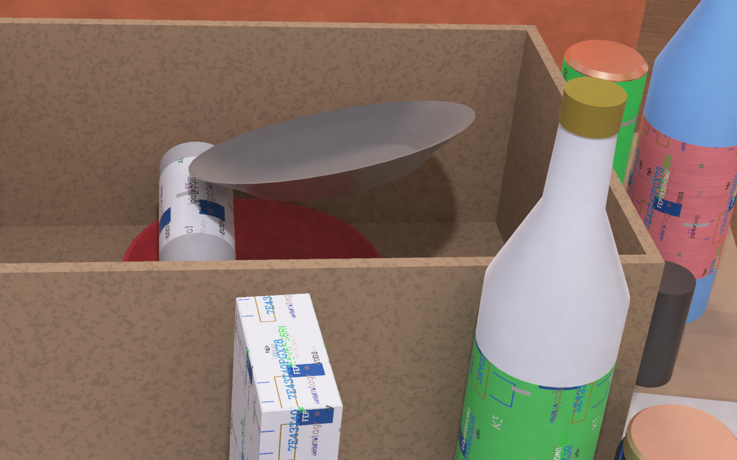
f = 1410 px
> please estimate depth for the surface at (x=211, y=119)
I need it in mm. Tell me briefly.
Roughly 1026 millimeters.
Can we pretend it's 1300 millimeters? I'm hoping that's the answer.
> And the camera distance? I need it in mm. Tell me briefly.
About 1026 millimeters from the camera.
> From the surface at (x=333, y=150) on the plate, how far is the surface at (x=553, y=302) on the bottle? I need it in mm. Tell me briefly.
Straight line: 315 millimeters.
